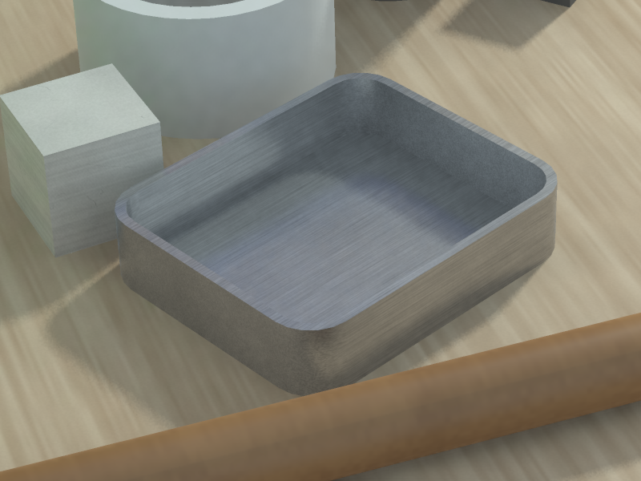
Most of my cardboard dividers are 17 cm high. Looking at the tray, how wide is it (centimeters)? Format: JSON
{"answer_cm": 12.2}
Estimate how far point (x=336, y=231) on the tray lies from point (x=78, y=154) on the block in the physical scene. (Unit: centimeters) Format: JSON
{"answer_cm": 8.7}
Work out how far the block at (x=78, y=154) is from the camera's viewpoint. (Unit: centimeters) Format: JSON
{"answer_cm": 76.1}
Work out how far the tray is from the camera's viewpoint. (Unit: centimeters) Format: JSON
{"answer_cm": 78.1}
